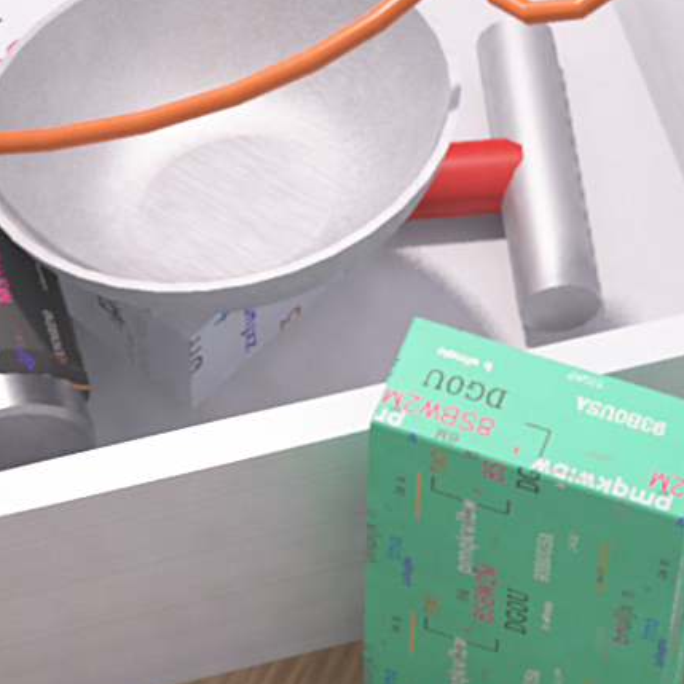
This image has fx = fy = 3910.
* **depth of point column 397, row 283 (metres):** 1.28
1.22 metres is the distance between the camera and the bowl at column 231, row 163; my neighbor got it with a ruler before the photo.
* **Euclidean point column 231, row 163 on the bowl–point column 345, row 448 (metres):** 0.14
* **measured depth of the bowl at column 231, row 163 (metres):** 1.22
